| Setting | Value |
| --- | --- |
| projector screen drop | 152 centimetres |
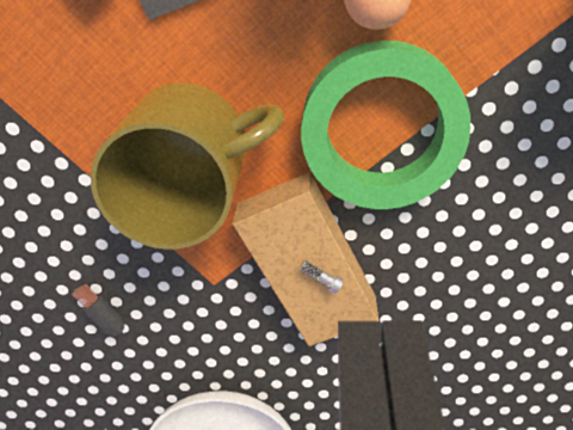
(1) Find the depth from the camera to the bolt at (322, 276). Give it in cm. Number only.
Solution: 41.3
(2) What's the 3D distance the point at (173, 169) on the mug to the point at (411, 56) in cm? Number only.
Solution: 18
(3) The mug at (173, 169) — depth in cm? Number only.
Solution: 42.2
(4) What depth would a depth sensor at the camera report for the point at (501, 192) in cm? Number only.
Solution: 42.4
